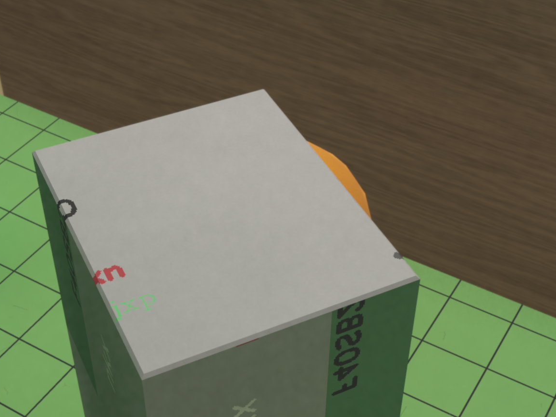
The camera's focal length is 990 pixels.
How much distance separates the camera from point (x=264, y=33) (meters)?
0.575 metres
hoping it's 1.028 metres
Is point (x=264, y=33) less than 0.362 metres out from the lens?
no
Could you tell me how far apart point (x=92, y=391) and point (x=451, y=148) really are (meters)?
0.311 metres
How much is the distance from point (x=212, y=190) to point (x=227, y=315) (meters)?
0.043 metres
